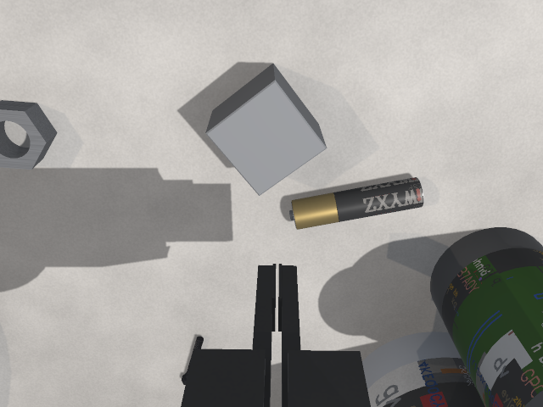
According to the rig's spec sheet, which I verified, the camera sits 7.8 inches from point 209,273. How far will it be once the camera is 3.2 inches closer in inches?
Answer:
4.6 inches
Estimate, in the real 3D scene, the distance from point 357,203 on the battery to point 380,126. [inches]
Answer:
1.1 inches
